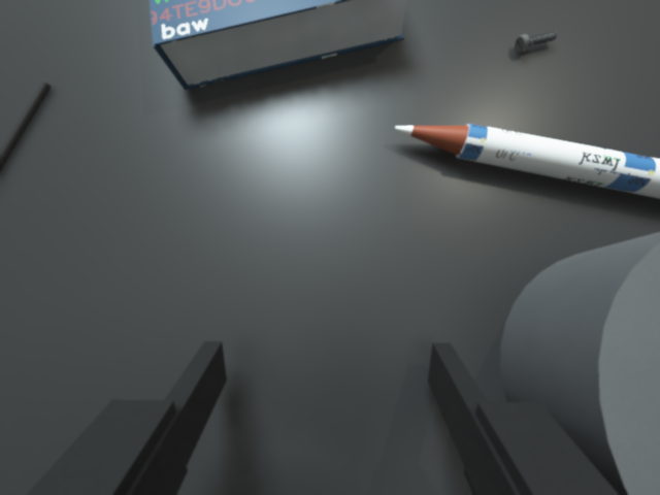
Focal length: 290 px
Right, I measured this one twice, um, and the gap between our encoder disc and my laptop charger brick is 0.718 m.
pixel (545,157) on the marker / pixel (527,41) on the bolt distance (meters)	0.068
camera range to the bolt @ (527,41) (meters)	0.144
